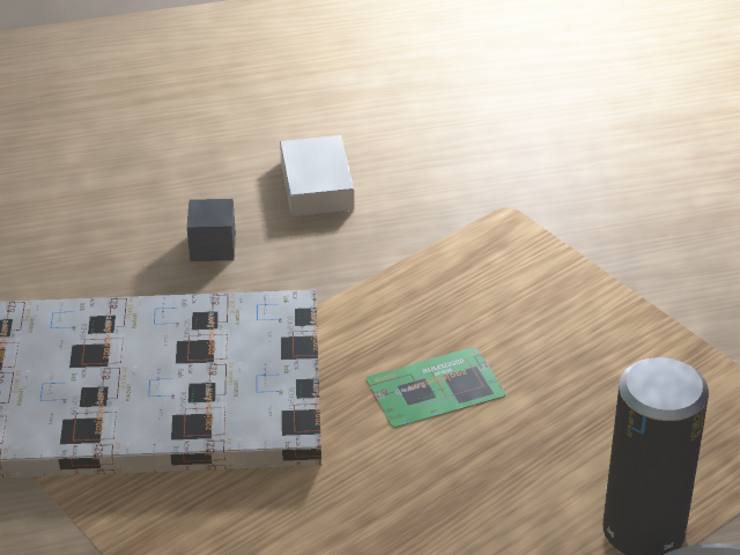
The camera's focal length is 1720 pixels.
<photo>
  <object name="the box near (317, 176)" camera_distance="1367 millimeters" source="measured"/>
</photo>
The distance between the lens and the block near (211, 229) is 1303 millimeters.
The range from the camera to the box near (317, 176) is 1367 millimeters.
